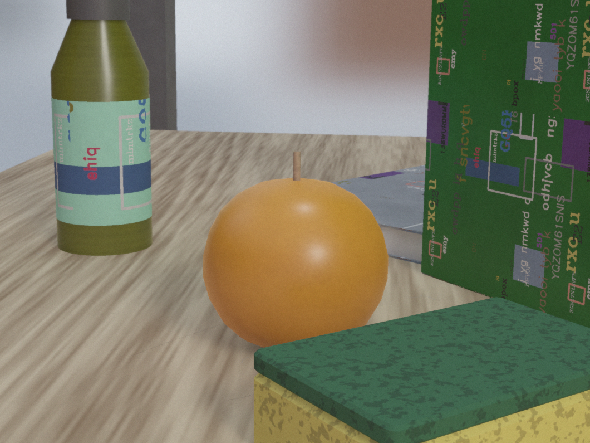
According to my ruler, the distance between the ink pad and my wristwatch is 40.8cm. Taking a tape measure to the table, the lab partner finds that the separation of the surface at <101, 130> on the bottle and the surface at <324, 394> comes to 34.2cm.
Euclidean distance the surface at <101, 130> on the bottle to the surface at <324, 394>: 34.2cm
